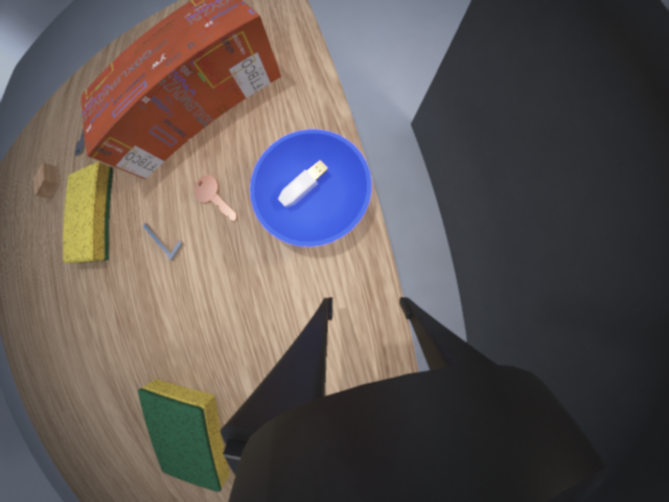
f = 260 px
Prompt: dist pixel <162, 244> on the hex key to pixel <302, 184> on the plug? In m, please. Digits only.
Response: 0.13

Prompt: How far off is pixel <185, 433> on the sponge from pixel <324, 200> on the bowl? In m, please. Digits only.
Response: 0.22

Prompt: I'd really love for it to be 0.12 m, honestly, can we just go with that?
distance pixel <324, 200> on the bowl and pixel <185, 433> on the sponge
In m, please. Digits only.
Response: 0.22

